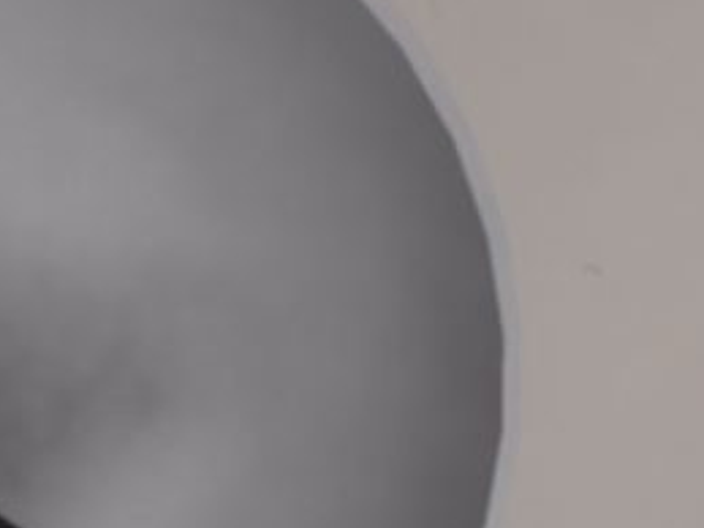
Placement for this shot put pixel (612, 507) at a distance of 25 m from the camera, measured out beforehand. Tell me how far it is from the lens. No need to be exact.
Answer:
That 25 m doesn't fit this picture. I'd estimate 25 cm.
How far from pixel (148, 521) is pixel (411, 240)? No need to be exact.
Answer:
Around 7 cm.
